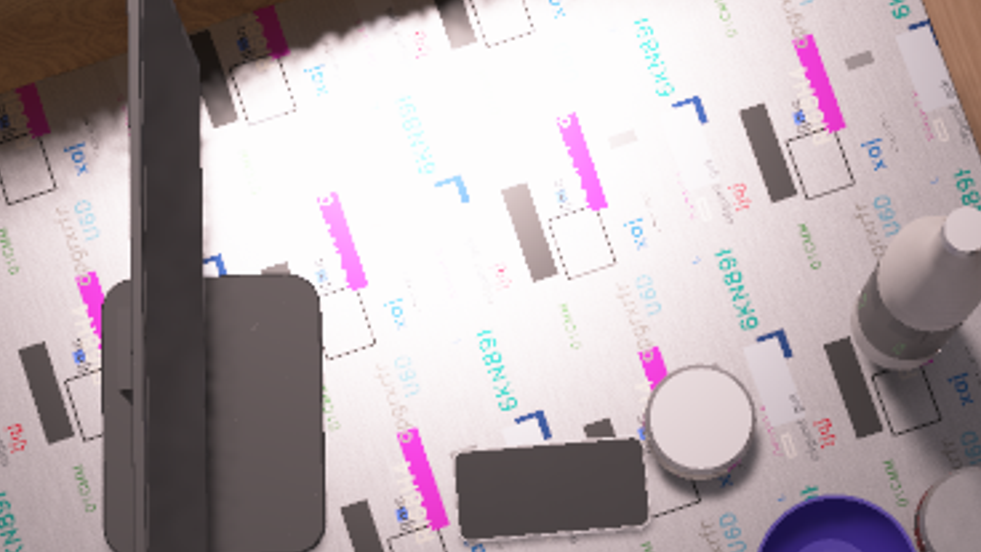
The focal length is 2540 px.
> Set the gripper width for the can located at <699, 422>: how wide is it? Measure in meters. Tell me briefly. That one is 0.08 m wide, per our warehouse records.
0.08 m
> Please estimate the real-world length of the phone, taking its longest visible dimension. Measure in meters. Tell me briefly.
0.14 m.
